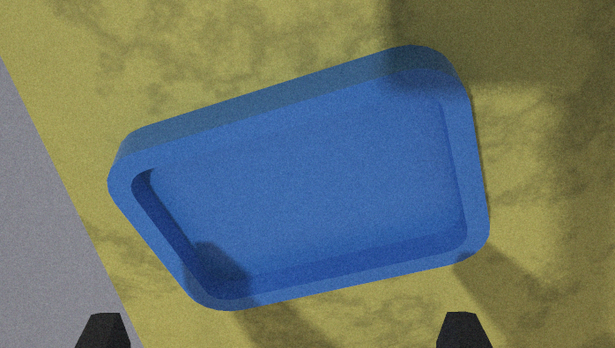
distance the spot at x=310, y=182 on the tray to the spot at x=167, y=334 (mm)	95
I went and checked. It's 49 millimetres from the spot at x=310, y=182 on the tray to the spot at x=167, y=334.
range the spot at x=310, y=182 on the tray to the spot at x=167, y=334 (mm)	49
